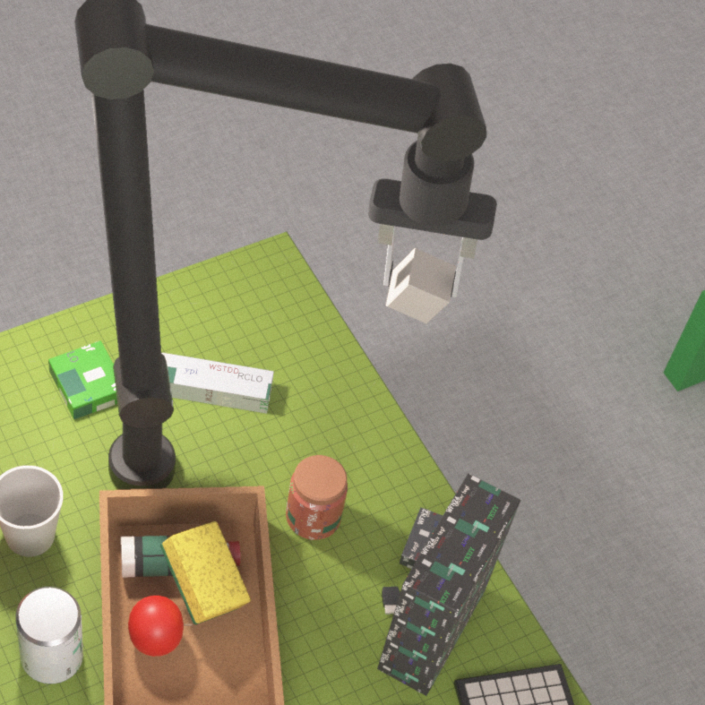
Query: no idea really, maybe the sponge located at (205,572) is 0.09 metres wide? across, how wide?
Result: 0.07 metres
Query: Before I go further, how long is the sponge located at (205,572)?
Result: 0.11 metres
